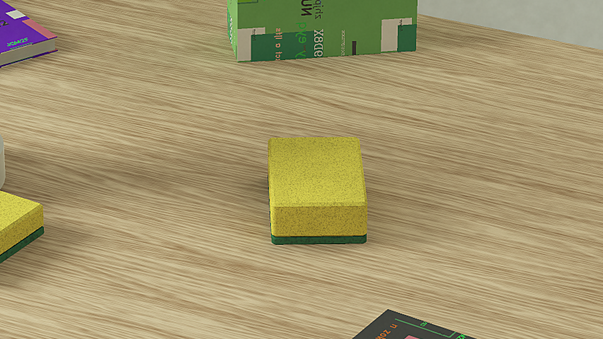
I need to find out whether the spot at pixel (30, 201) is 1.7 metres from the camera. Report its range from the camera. approximately 1.85 metres
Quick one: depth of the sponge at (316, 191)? approximately 1.85 metres
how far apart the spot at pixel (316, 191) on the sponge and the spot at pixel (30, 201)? approximately 0.2 metres
